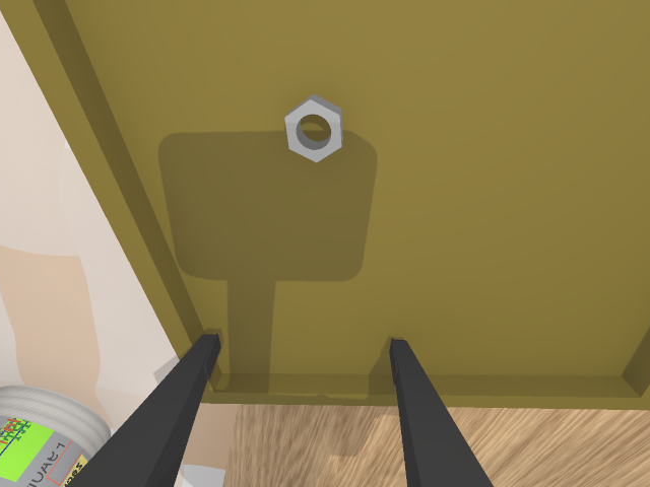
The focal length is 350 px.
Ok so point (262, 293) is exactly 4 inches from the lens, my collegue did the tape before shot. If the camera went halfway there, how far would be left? 2 inches
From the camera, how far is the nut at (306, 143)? 3 inches
